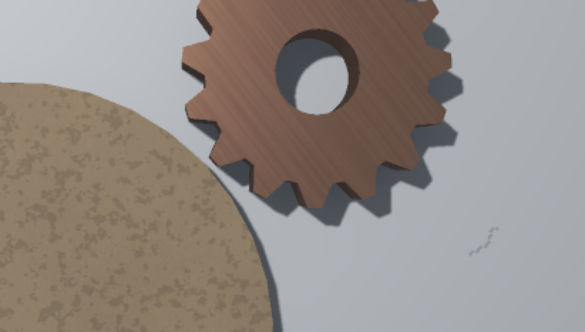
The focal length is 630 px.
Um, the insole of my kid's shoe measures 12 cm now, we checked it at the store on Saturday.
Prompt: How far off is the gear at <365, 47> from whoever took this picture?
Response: roughly 12.2 cm

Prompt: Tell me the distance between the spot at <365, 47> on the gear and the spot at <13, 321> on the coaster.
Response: roughly 8.5 cm

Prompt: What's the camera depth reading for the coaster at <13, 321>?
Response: roughly 11.3 cm

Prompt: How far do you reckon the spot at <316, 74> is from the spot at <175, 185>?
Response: roughly 3.6 cm

